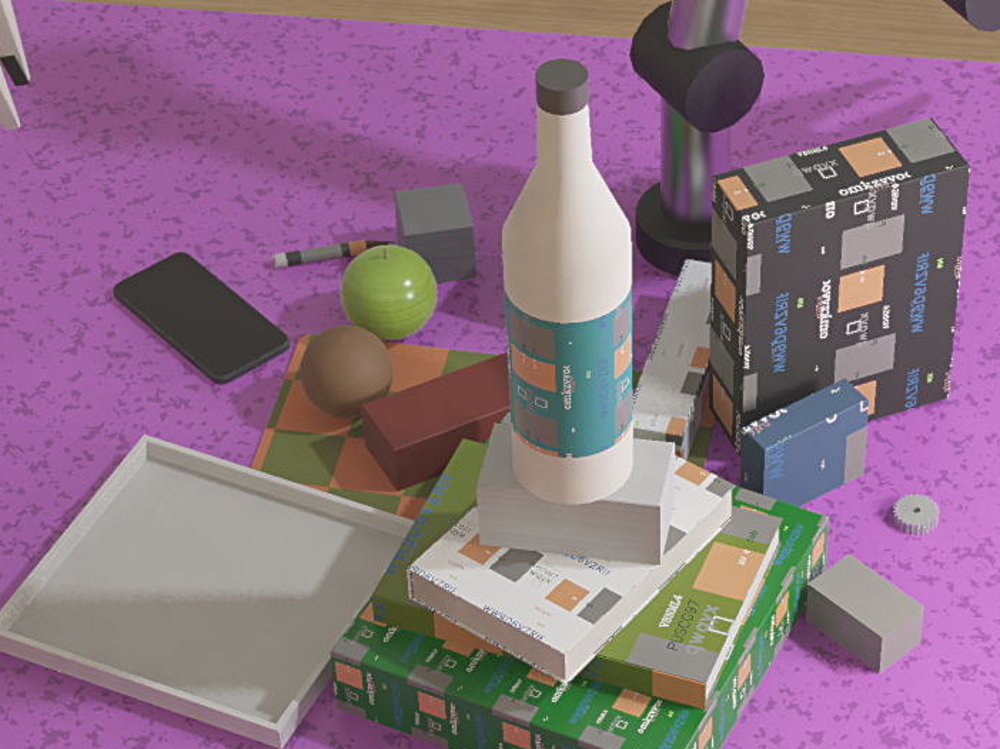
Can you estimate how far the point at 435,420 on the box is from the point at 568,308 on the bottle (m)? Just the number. 0.37
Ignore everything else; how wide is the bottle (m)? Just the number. 0.07
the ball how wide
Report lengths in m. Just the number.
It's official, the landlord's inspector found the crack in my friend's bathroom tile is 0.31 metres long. 0.07
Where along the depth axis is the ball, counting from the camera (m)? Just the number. 2.09
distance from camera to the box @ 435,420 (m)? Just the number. 2.08
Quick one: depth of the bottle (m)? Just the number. 1.73
